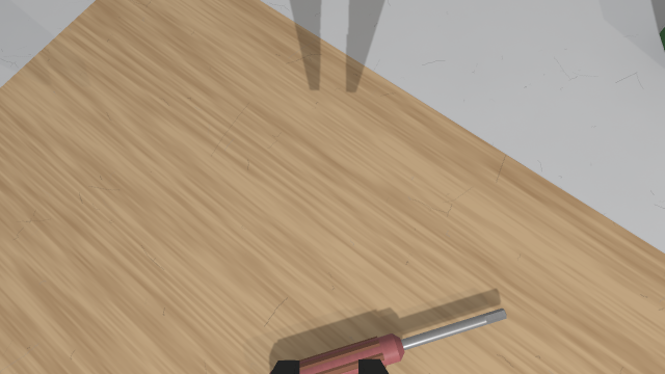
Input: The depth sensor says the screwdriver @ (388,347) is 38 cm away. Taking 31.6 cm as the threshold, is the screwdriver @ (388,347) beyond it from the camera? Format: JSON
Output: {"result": true}
